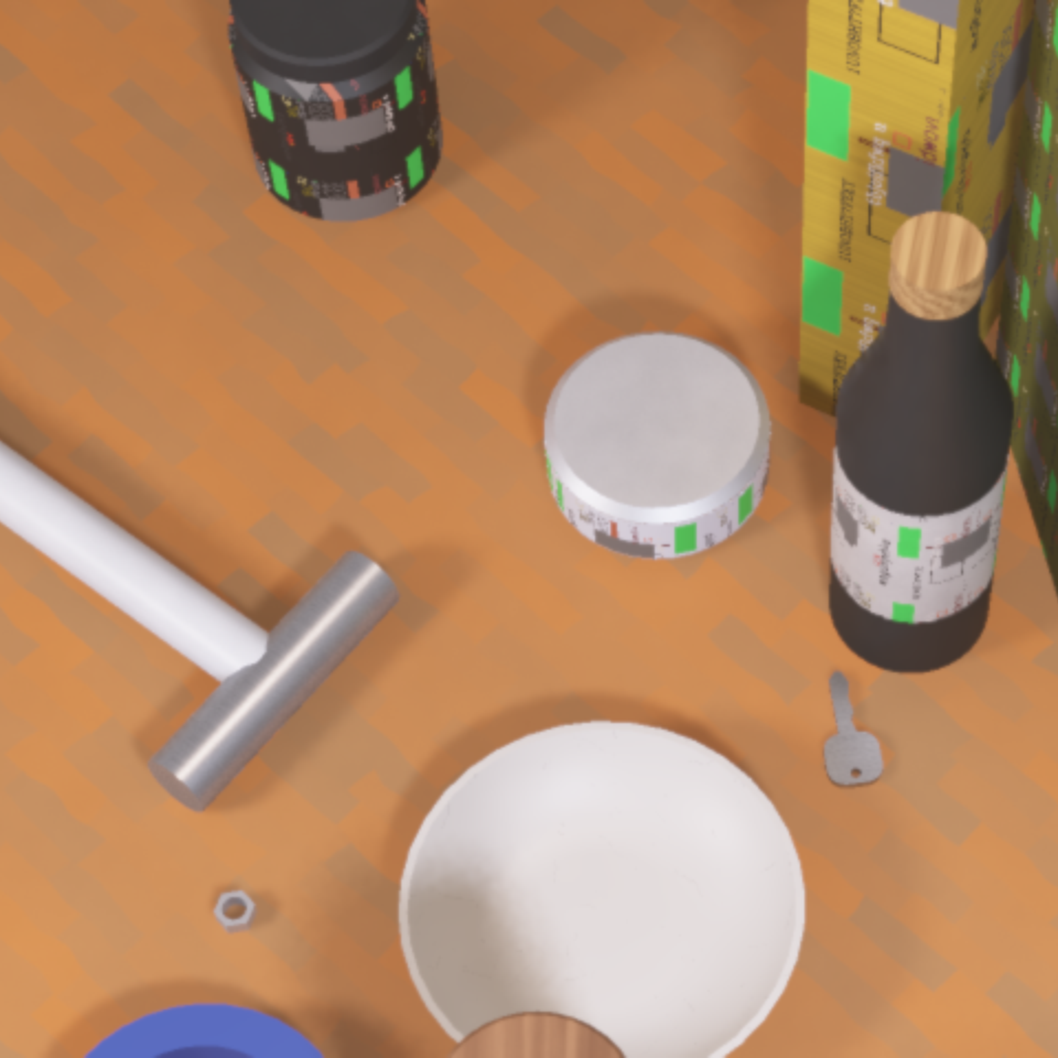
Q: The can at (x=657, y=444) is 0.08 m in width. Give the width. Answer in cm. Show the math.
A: Physical span ≈ 8.0 cm, as given
No estimate is needed, so the answer is 8.0 cm.
